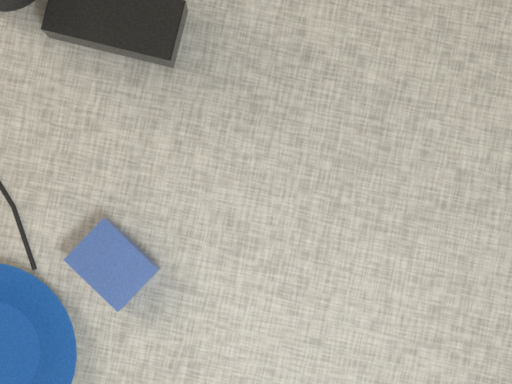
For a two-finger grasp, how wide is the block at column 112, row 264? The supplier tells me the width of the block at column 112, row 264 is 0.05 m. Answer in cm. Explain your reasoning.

Actual size ≈ 5.0 cm, as given
There's nothing to calculate: the width is 5.0 cm.
